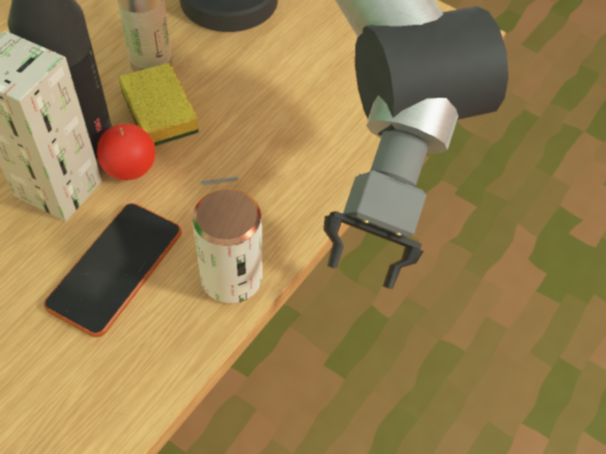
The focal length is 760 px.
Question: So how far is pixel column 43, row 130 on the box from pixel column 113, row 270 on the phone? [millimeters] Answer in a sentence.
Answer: The straight-line distance between pixel column 43, row 130 on the box and pixel column 113, row 270 on the phone is 166 mm.

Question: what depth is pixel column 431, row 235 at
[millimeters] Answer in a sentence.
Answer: In camera coordinates, pixel column 431, row 235 has a depth of 1776 mm.

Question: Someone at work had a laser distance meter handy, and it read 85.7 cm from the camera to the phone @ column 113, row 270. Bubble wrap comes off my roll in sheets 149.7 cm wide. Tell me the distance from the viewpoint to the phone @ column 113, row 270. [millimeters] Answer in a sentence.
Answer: The phone @ column 113, row 270 sits 857 mm from the camera.

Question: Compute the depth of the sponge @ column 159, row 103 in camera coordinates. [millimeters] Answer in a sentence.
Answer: The sponge @ column 159, row 103 is at a depth of 974 mm.

